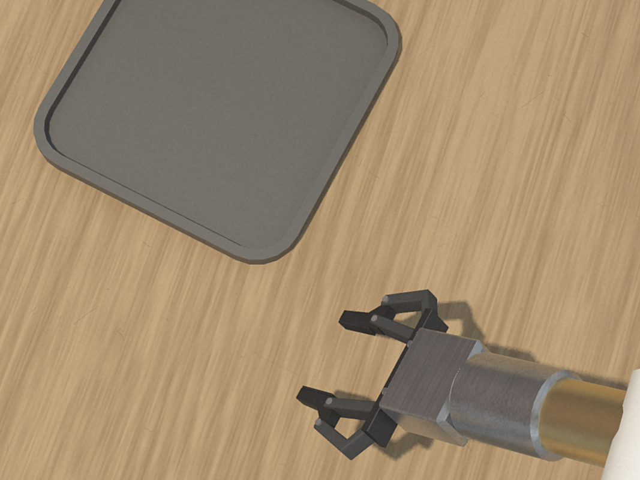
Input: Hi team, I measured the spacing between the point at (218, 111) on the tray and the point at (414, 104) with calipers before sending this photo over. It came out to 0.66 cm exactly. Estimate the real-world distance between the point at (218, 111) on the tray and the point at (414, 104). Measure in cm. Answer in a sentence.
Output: It looks closer to 14.5 cm, so I'd double-check that 0.66 cm.
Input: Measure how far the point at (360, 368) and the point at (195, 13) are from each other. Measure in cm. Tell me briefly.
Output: 29.5 cm
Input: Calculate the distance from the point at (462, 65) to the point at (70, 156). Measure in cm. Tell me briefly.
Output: Roughly 29.7 cm in a straight line.
